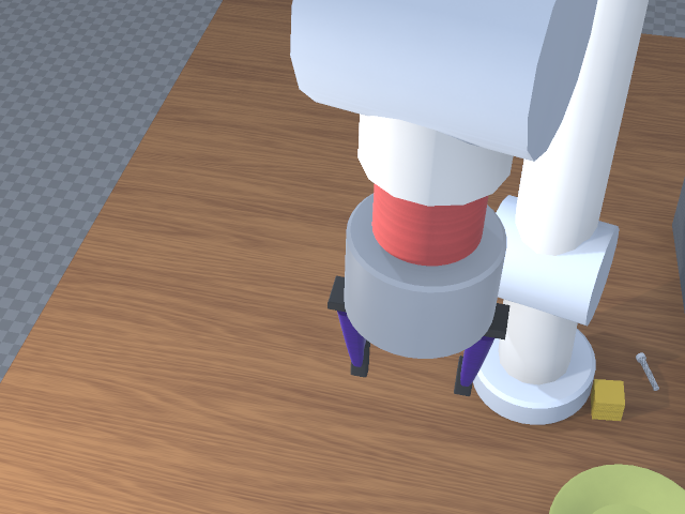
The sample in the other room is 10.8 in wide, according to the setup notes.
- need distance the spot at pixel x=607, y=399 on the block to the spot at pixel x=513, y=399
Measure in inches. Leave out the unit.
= 3.5
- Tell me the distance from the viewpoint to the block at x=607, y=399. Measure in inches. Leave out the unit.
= 38.9
